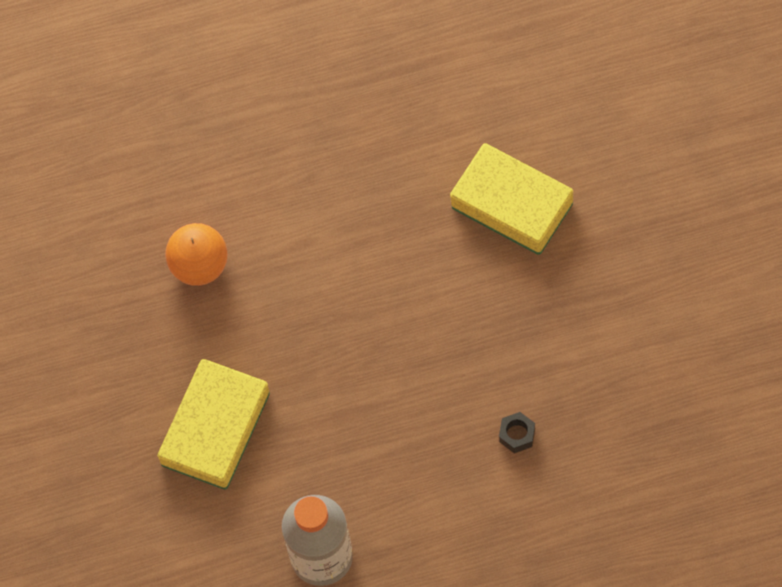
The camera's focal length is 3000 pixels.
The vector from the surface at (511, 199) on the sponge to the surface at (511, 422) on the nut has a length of 23 cm.
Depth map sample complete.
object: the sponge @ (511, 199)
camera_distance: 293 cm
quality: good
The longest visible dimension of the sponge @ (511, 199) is 11 cm.
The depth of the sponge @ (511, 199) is 293 cm.
